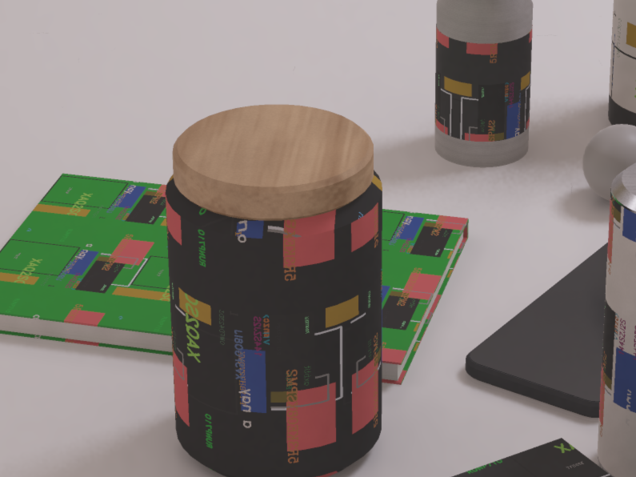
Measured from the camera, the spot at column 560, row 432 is 1061 millimeters away.
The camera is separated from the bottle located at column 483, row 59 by 1264 millimeters.
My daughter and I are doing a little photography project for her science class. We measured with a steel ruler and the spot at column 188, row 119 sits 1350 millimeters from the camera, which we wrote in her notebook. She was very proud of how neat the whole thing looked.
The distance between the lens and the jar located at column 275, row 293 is 978 millimeters.
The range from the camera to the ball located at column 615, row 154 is 1231 millimeters.
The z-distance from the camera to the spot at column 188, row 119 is 1350 millimeters.
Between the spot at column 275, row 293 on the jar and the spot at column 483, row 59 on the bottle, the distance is 325 millimeters.
